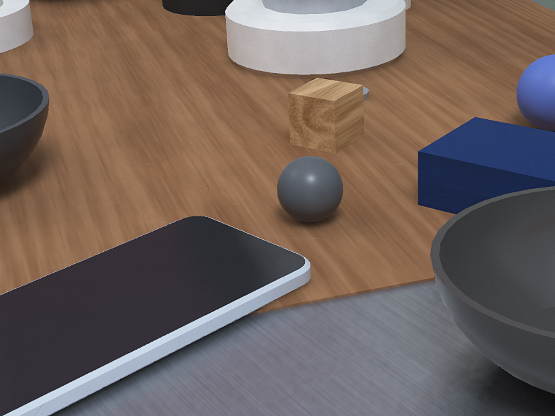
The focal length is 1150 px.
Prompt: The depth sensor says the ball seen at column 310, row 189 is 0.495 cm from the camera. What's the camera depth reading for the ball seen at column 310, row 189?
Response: 0.495 cm can't be right. It looks like about 0.495 metres.

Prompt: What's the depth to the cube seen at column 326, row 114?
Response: 0.582 metres

